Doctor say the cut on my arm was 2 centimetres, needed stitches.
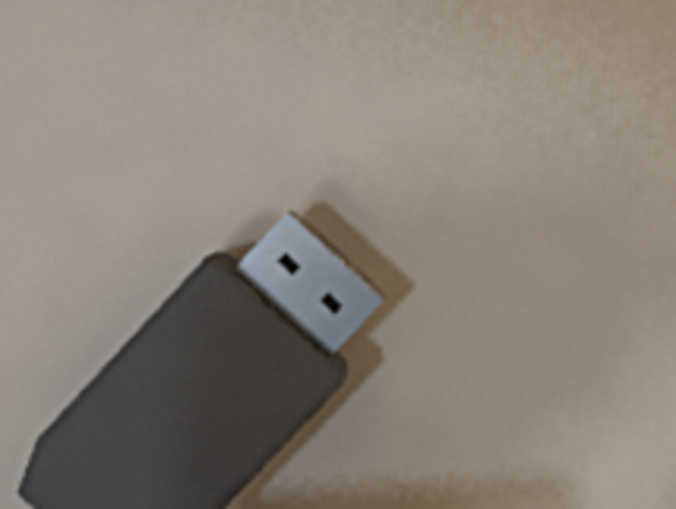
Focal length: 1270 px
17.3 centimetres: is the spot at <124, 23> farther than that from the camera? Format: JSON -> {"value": false}
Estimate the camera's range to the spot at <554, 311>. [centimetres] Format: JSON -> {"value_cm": 14.4}
